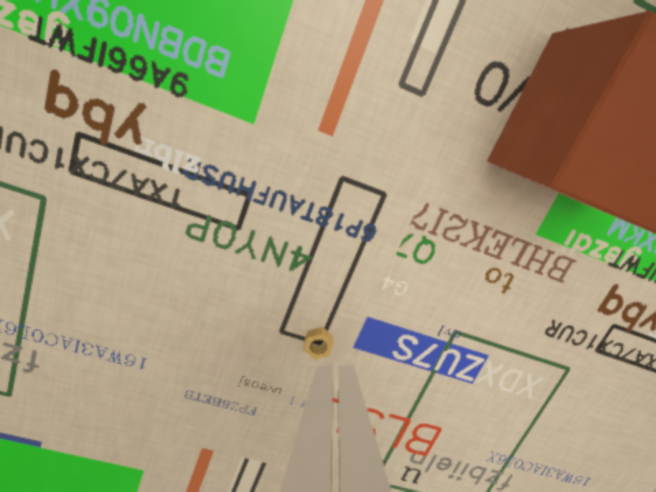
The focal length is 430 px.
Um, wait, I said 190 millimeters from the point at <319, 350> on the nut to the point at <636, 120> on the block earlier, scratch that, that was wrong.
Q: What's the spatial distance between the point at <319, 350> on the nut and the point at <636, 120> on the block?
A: Roughly 156 millimeters.
